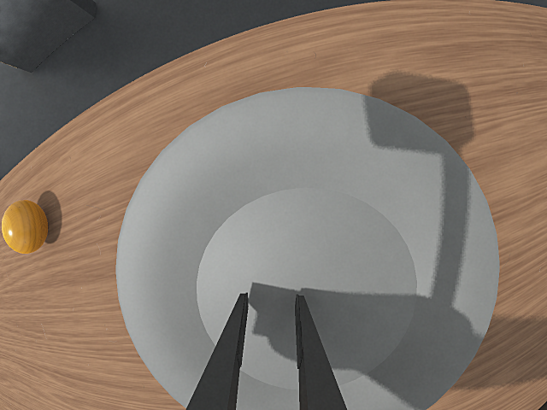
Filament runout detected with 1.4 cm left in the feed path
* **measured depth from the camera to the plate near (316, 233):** 13.3 cm
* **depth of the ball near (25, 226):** 13.3 cm
